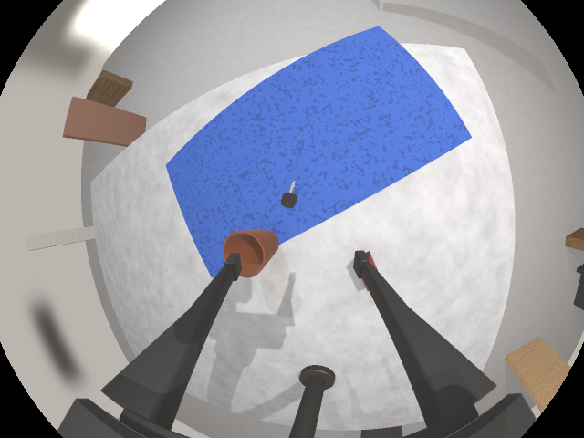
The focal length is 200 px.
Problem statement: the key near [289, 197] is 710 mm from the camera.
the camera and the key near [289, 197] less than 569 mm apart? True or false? false
